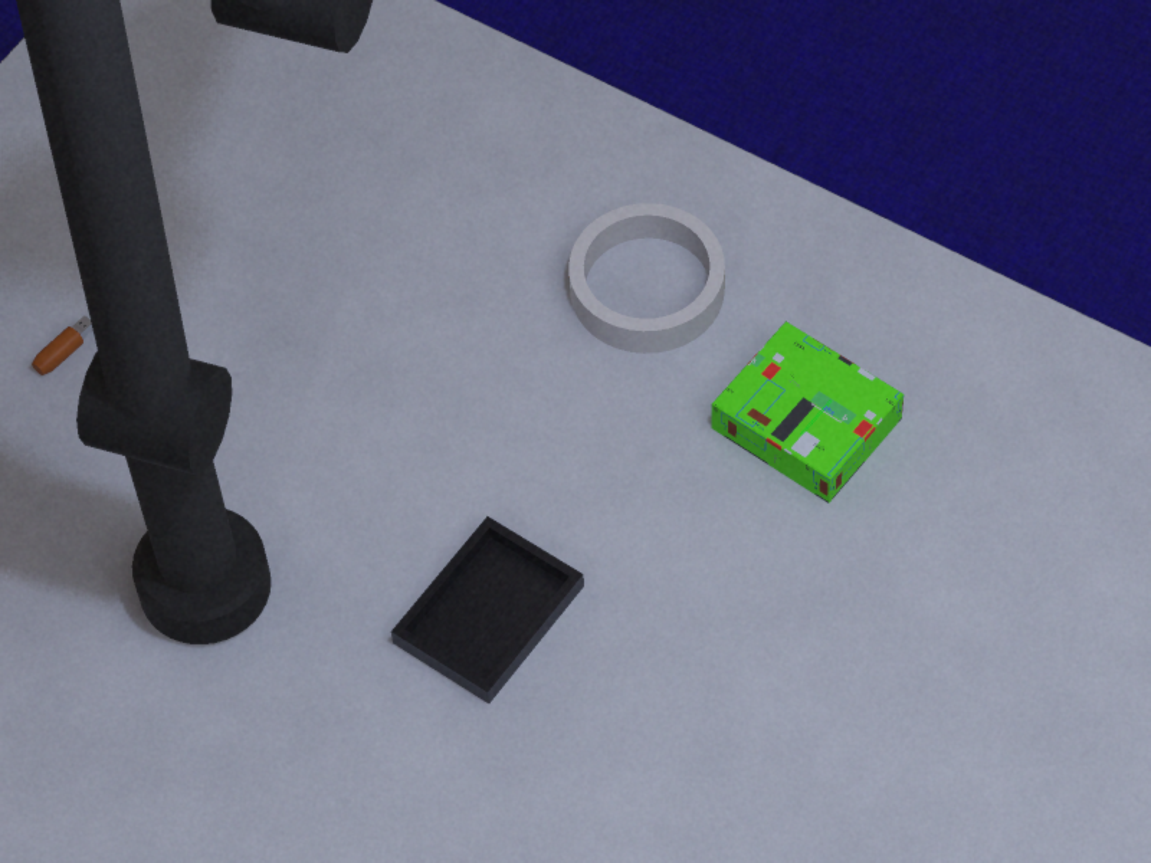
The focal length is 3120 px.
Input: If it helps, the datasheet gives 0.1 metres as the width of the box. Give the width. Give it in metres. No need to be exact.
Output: 0.1 metres
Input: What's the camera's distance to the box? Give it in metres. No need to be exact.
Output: 2 metres
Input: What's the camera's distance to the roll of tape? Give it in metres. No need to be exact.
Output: 2.1 metres
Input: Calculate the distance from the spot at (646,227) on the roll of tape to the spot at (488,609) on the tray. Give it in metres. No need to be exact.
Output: 0.3 metres
